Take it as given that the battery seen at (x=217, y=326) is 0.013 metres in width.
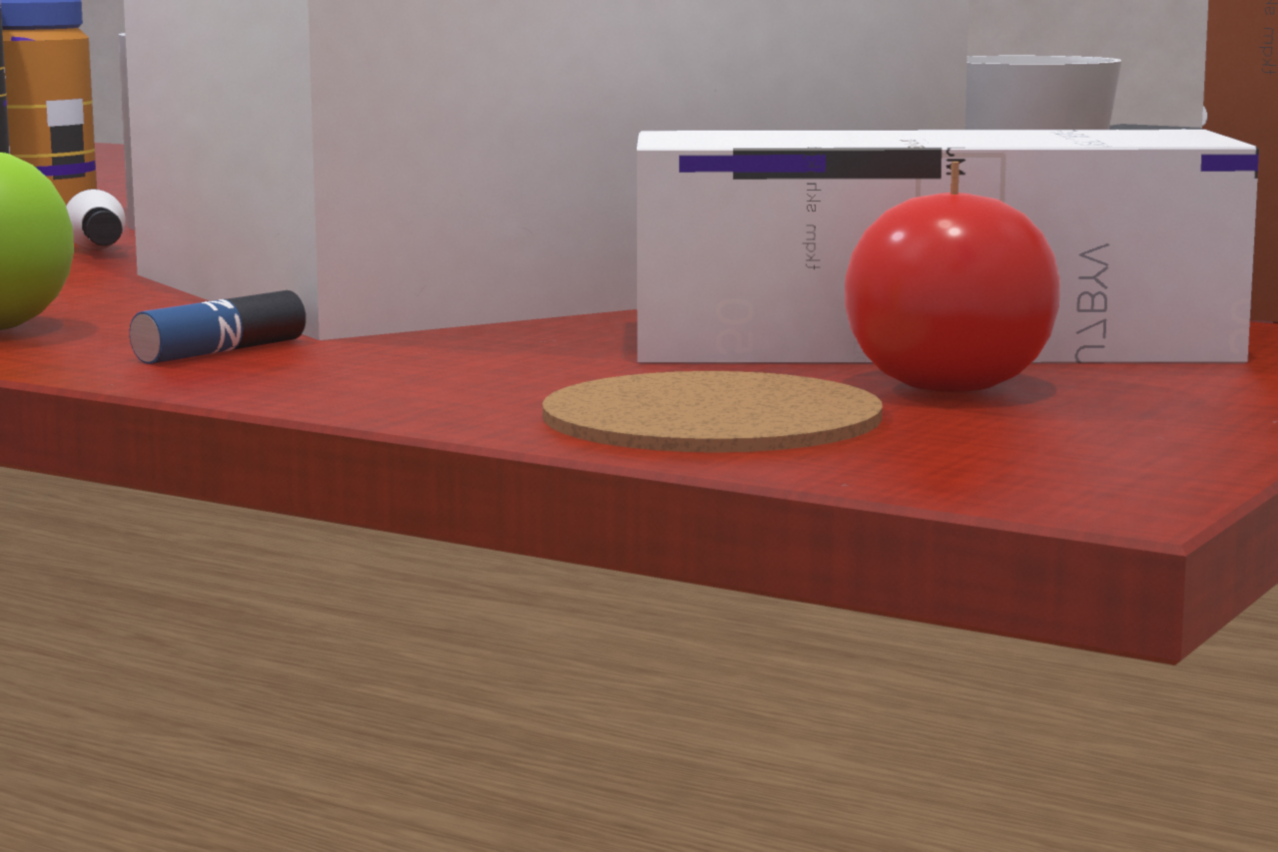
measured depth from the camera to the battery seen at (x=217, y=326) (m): 0.567
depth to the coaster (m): 0.486
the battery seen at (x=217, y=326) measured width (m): 0.013
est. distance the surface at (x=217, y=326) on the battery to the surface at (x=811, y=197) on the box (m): 0.154
